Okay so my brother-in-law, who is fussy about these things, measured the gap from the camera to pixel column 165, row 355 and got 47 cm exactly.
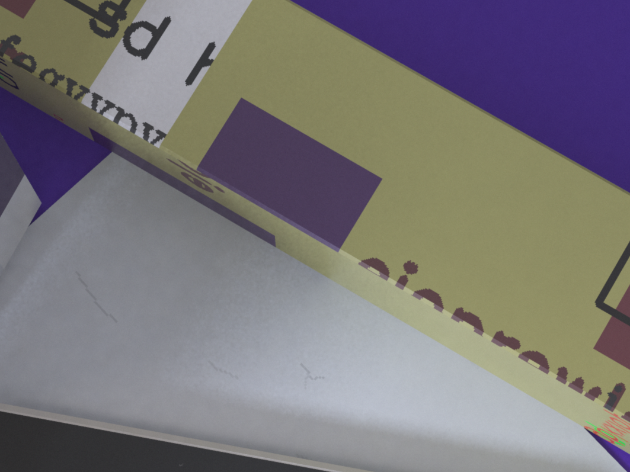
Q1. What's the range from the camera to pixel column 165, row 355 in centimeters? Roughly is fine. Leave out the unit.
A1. 47

